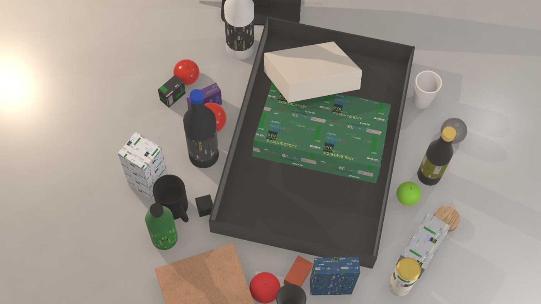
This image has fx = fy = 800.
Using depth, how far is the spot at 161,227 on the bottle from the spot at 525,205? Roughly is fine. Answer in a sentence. The segment joining the spot at 161,227 on the bottle and the spot at 525,205 has a length of 90 centimetres.
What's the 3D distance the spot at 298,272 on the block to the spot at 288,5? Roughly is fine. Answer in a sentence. The direct distance between the spot at 298,272 on the block and the spot at 288,5 works out to 78 centimetres.
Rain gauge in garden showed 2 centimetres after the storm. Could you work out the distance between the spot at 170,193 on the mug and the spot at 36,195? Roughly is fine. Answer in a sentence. The straight-line distance between the spot at 170,193 on the mug and the spot at 36,195 is 33 centimetres.
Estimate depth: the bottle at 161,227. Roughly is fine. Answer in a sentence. Measured from the camera, the bottle at 161,227 is 179 centimetres away.
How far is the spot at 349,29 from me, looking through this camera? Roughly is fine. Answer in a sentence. The distance between the lens and the spot at 349,29 is 220 centimetres.
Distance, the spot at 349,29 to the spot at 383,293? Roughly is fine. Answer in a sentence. The vector from the spot at 349,29 to the spot at 383,293 has a length of 75 centimetres.
